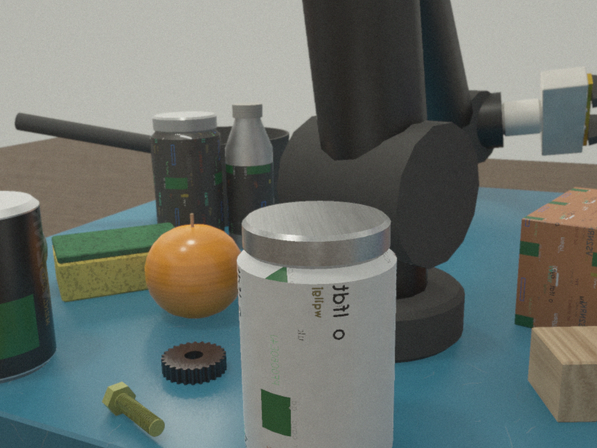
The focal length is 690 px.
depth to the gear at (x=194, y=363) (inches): 16.9
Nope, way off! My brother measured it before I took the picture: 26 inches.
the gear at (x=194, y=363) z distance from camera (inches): 26
